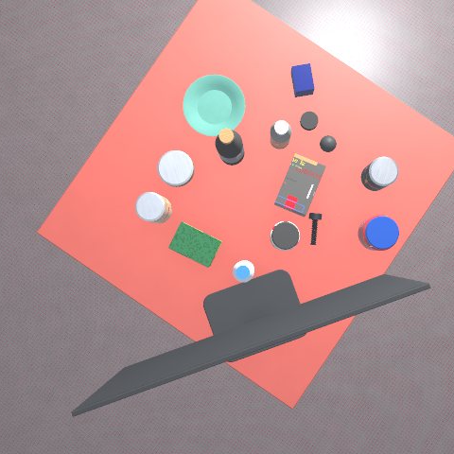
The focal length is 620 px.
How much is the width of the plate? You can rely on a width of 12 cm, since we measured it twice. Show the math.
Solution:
Physical size = 12.0 cm (from the question)
So the width is 12.0 cm.
